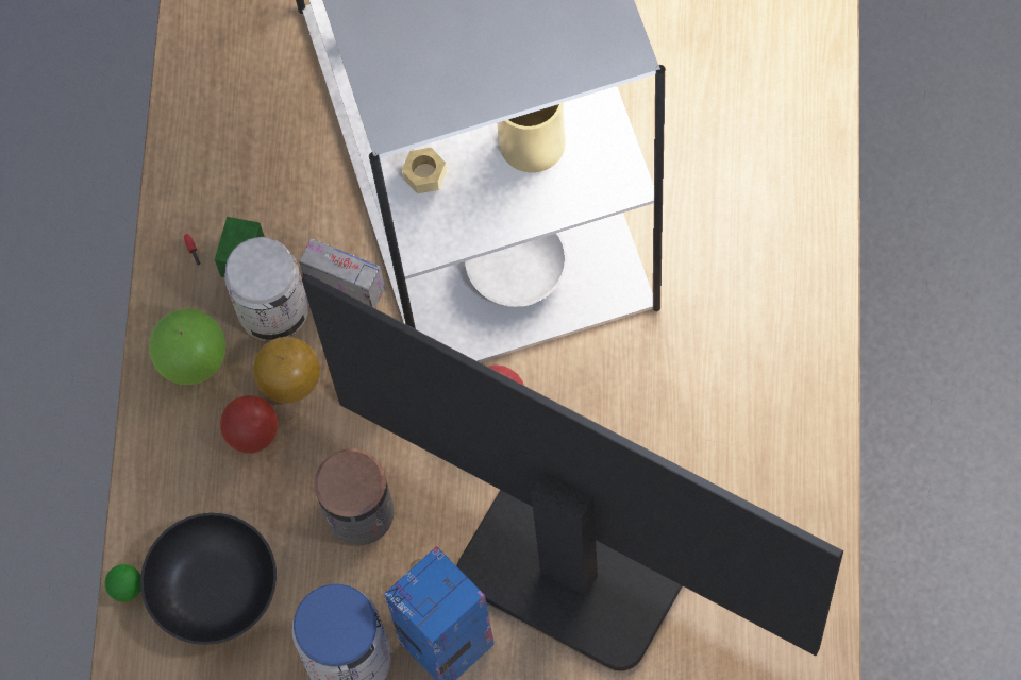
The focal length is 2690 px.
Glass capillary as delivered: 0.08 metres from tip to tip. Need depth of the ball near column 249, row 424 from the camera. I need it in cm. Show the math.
Actual size ≈ 6.0 cm
Endpoints: (223, 411), (273, 436)
Size in pixels = sqrt((273 - 223)^2 + (436 - 411)^2) = 56 px
Distance from the camera = focal length * actual size / size in pixels = 2690 * 6.0 / 56 = 288.2 cm
